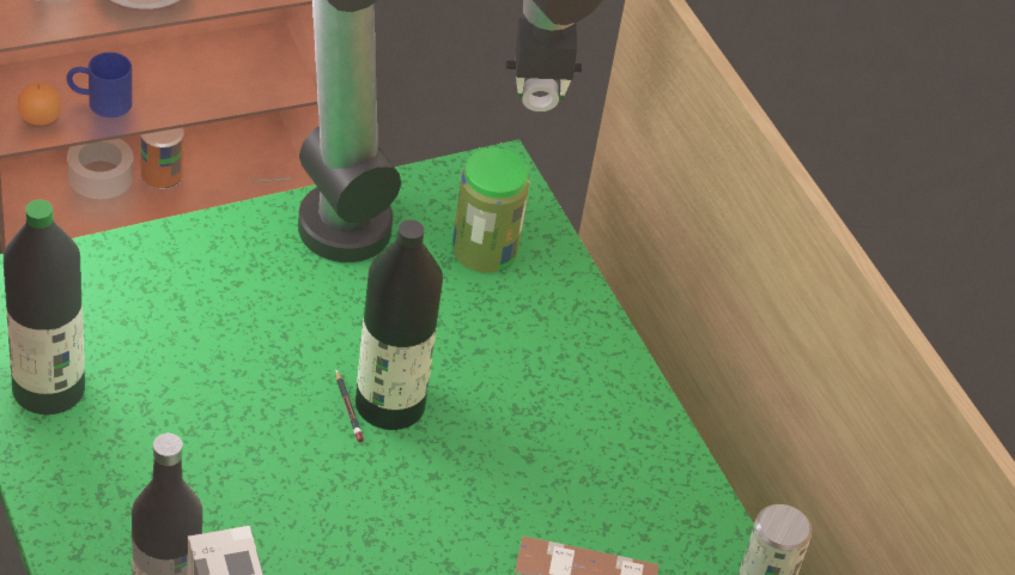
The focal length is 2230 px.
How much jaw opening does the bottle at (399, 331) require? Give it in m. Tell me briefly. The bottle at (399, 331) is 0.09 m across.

0.09 m

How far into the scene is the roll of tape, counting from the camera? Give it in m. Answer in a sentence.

The camera is 3.2 m from the roll of tape.

